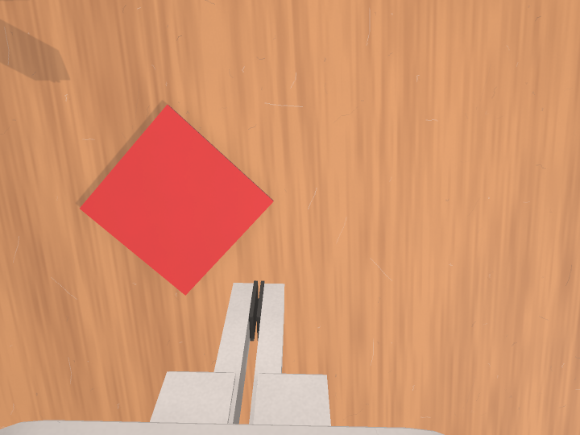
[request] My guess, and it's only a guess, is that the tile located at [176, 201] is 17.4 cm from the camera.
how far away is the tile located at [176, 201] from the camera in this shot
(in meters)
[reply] 0.203 m
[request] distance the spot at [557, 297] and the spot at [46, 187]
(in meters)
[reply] 0.285 m
